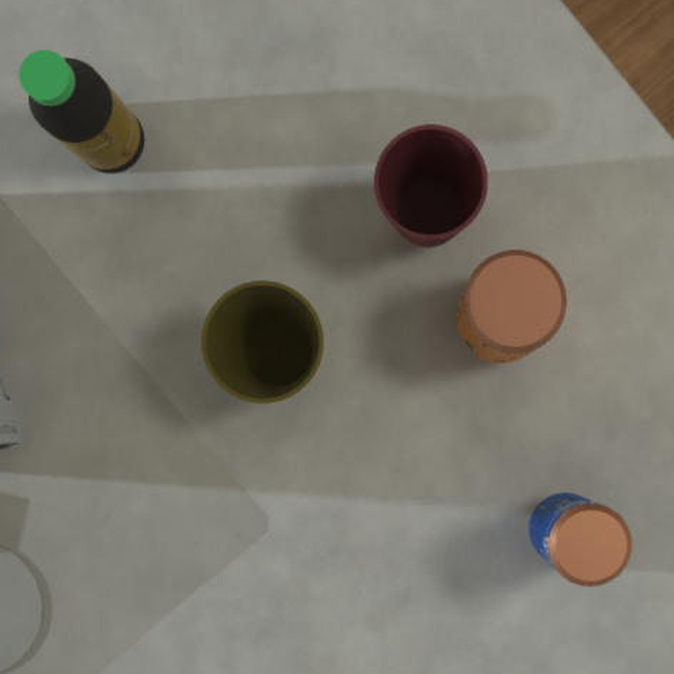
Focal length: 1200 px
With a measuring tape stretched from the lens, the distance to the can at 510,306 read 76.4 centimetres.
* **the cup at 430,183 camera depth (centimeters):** 89.2
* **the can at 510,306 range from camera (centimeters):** 76.4
